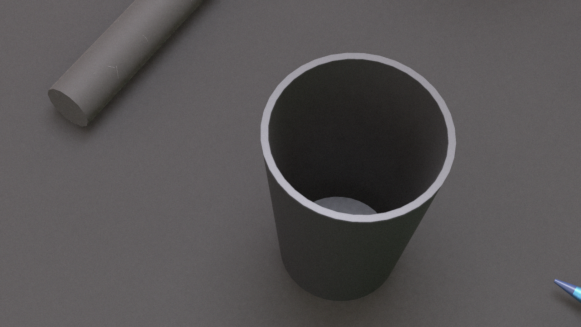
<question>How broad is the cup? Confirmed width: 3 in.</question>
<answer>From what you told me, 3 in.</answer>
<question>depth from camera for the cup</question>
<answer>Depth: 24 in.</answer>
